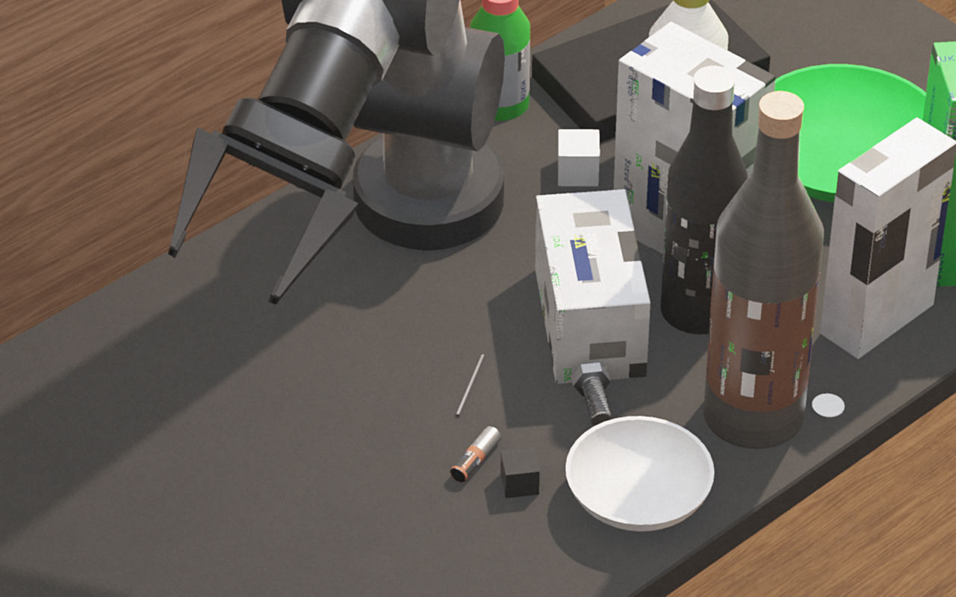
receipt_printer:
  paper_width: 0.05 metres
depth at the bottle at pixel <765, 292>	2.03 metres
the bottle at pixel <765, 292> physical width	0.07 metres
